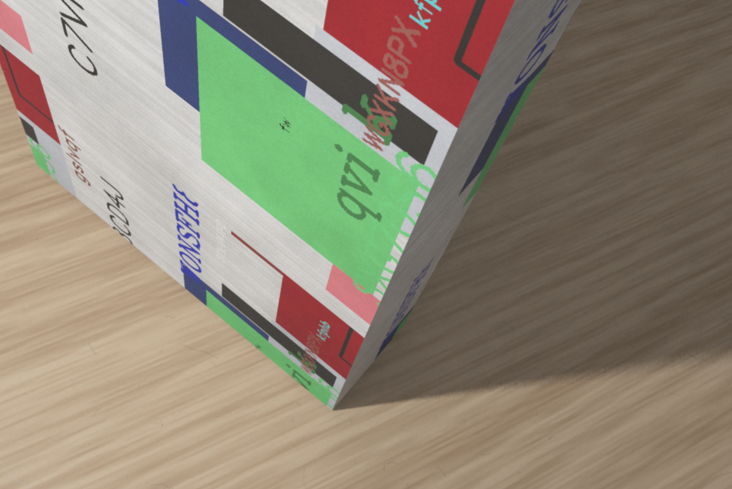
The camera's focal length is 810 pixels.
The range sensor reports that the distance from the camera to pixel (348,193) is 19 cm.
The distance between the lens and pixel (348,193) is 19 cm.
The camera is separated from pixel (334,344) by 26.4 cm.
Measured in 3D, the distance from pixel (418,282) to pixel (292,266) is 5 cm.
